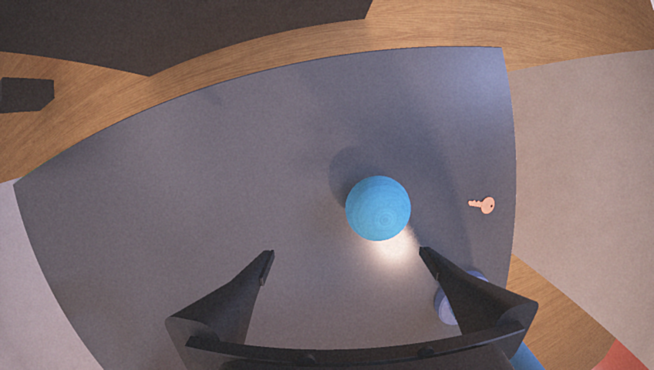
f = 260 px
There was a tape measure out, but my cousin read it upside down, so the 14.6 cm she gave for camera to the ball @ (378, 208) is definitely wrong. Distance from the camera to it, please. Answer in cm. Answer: 22.6
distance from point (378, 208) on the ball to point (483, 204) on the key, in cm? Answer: 17.4
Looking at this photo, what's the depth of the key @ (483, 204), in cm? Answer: 29.4
